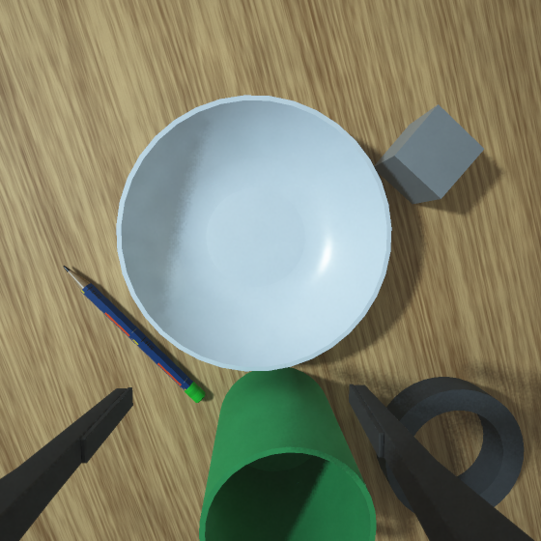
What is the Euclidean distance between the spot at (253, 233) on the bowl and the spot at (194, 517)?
Approx. 23.9 cm
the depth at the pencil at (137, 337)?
Approx. 26.6 cm
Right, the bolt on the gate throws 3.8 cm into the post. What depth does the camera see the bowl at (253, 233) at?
Approx. 26.7 cm
